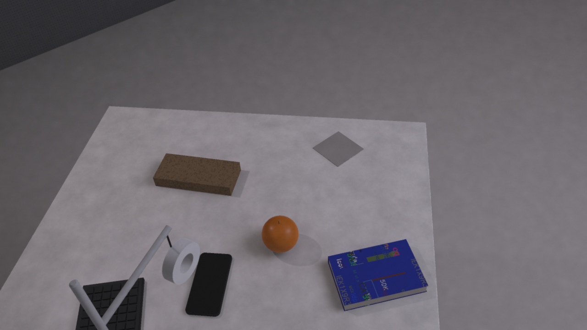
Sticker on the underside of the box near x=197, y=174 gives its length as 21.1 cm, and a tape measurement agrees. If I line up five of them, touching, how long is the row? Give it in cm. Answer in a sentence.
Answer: That comes to 105.5 cm.
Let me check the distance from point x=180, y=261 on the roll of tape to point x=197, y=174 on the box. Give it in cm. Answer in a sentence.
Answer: I get 58.6 cm.
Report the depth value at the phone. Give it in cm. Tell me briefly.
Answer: Depth: 112.8 cm.
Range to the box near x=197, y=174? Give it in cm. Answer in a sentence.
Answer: The camera is 132.9 cm from the box near x=197, y=174.
